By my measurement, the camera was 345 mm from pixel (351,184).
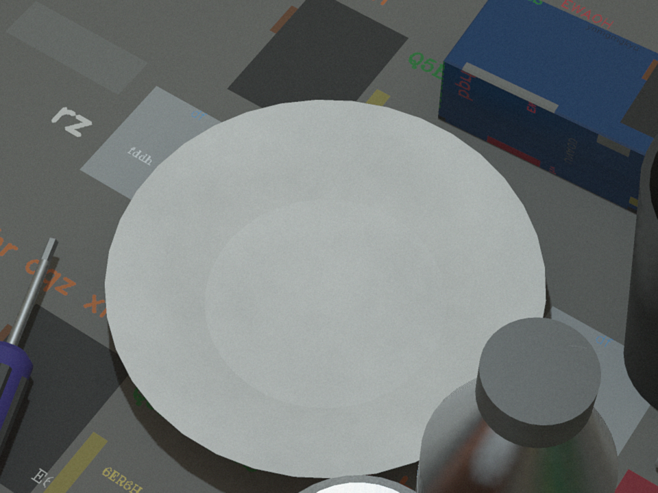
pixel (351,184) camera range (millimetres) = 345
